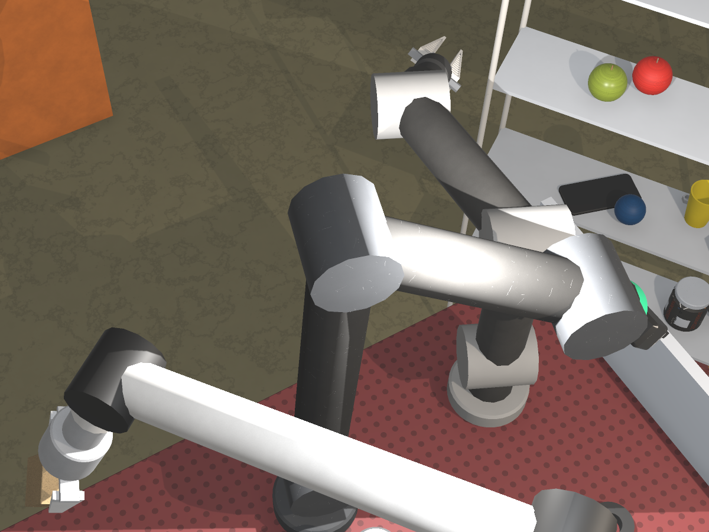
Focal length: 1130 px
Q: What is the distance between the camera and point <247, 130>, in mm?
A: Roughly 3206 mm.
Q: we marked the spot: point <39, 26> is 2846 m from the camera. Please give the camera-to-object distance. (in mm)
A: It looks closer to 2846 mm, so I'd double-check that 2846 m.
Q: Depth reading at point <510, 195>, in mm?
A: Roughly 1426 mm.
